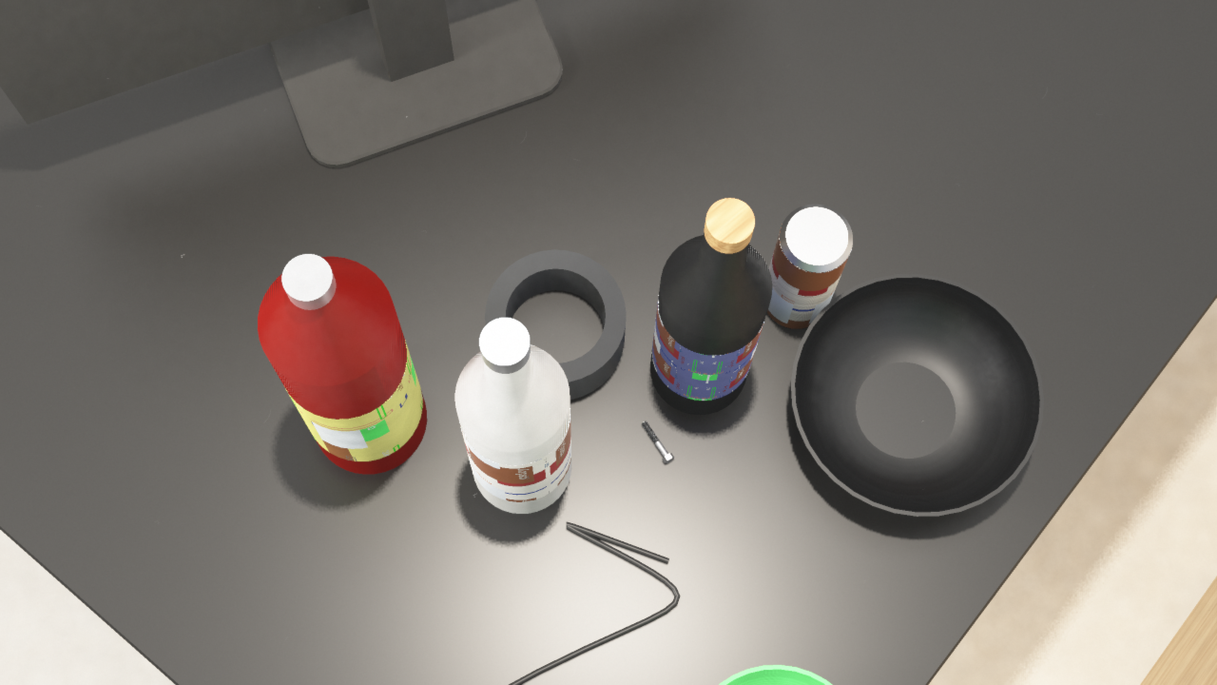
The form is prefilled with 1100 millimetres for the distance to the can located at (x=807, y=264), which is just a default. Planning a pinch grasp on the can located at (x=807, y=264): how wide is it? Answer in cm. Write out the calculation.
Depth ≈ 121.5 cm
Opposite edges: (773, 253), (838, 279)
Apparent span = sqrt((838 - 773)^2 + (279 - 253)^2) = 70 px
Focal length ≈ 1680 px
Real span = depth * apparent span / focal length = 121.5 * 70 / 1680 = 5.1 cm
